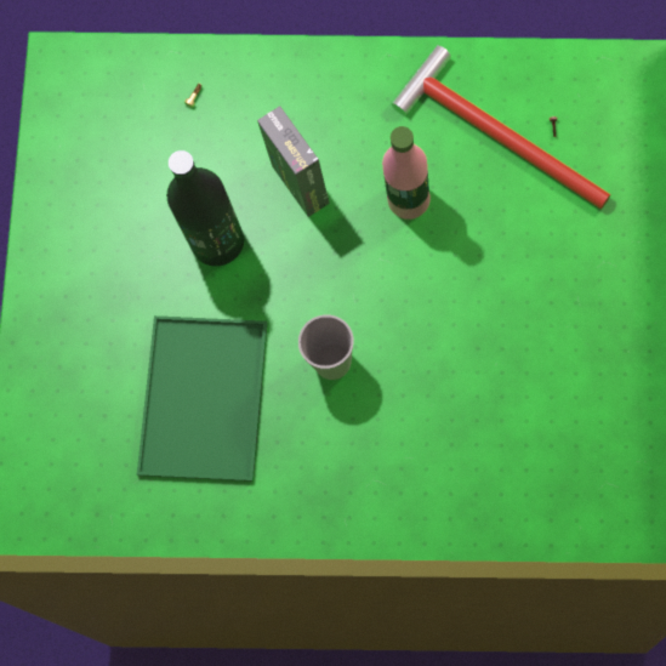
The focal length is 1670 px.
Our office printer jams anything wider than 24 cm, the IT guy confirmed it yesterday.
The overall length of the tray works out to 22 cm.
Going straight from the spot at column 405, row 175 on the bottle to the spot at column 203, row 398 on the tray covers 41 cm.
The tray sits 228 cm from the camera.
